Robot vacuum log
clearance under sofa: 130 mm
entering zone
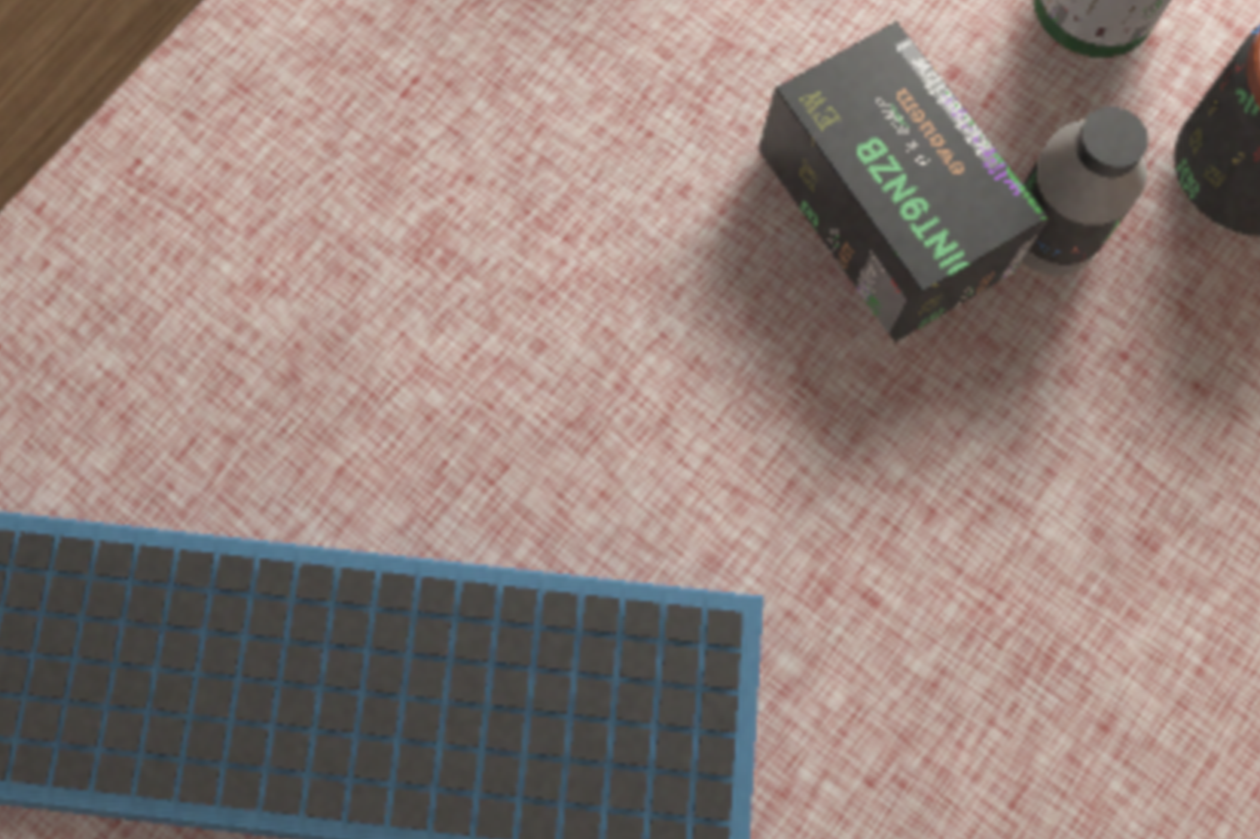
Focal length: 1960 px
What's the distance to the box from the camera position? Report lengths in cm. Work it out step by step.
Physical size ≈ 13.4 cm
Opposite edges: (818, 64), (978, 291)
Size in pixels = √((978 − 818)² + (291 − 64)²) = 278 px
Distance from the camera = focal length × physical size / size in pixels = 1960 × 13.4 / 278 = 94.5 cm
